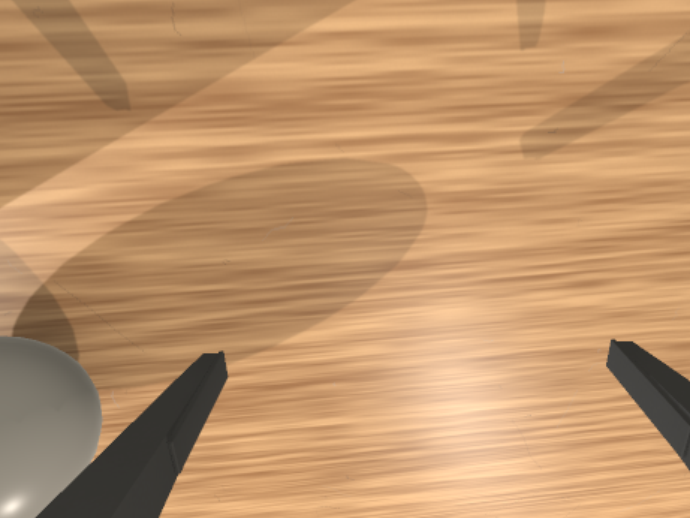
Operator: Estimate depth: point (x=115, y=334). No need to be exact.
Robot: About 7 inches.
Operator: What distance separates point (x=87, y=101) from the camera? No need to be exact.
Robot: About 5 inches.
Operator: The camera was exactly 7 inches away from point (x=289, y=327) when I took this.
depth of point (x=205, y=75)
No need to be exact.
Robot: About 5 inches.
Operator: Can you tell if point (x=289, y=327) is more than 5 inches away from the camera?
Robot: Yes.
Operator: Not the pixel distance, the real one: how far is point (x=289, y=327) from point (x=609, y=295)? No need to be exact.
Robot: About 5 inches.
